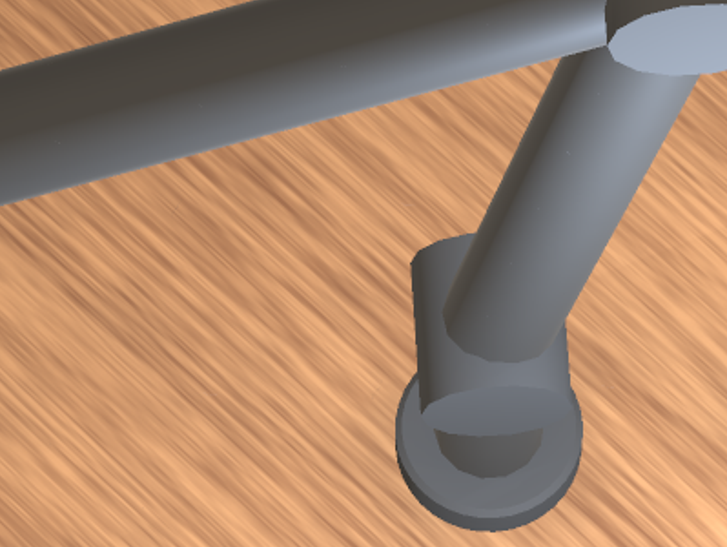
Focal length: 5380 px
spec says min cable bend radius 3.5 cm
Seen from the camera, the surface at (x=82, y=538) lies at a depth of 320 cm.
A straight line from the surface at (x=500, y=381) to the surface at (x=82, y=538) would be 34 cm long.
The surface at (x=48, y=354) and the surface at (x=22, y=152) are 60 cm apart.
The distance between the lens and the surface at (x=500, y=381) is 298 cm.
